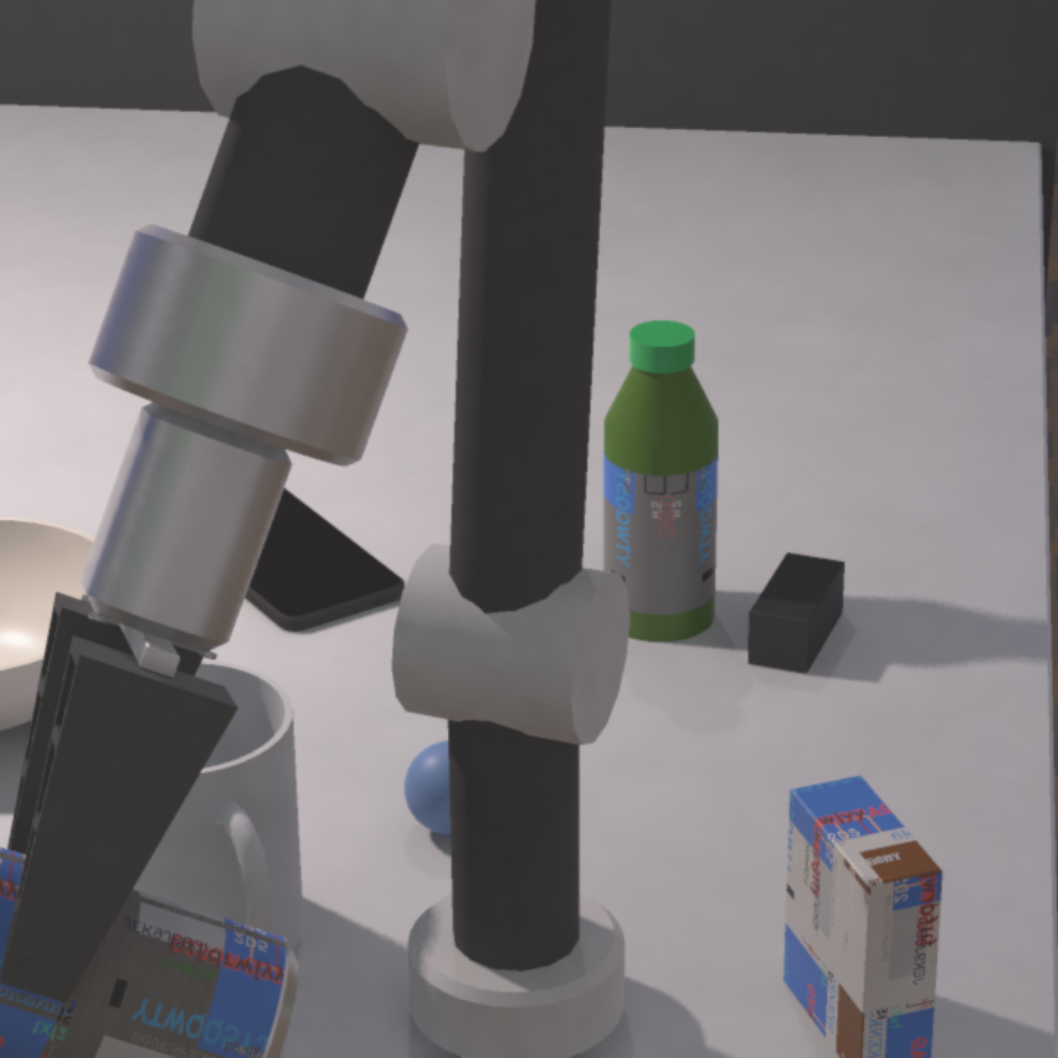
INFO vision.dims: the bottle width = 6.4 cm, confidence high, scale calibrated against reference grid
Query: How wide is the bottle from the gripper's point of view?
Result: 6.4 cm
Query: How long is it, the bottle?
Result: 19.1 cm.
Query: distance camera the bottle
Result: The camera is 181.2 cm from the bottle.
